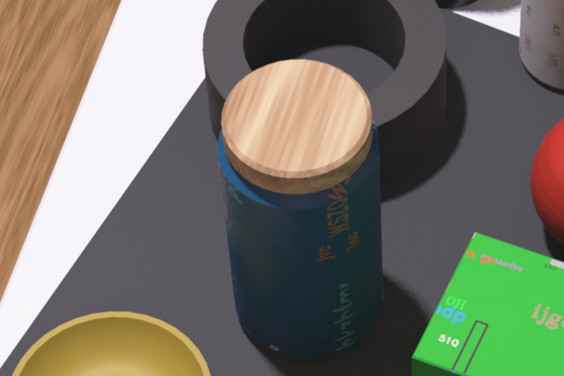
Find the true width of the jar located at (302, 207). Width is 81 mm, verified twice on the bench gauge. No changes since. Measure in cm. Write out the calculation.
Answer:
Actual size ≈ 8.1 cm (your figure)
Answer: 8.1 cm
